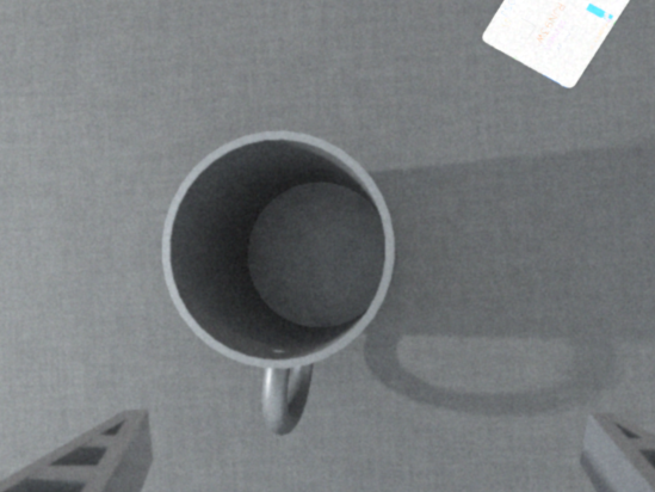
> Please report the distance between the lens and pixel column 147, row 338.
32.4 cm.
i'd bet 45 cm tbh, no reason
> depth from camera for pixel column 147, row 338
32.4 cm.
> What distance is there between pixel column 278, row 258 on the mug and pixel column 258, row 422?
9.2 cm.
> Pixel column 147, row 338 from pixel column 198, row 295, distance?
11.6 cm.
